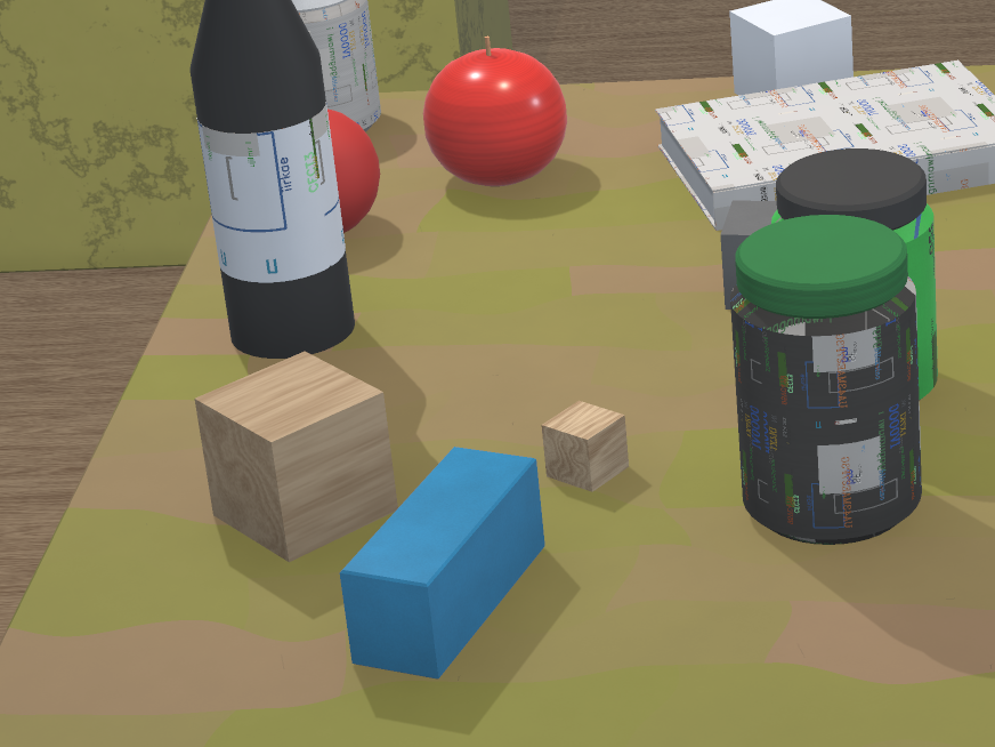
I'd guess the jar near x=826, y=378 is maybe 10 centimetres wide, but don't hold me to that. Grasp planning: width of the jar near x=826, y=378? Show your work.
Depth: about 106.2 cm
Opposite edges: (736, 383), (917, 376)
Size in the image = sqrt((917 - 736)^2 + (383 - 376)^2) = 181 px
Focal length: about 2690 px
Actual size = depth * size in the image / focal length = 106.2 * 181 / 2690 = 7.1 cm
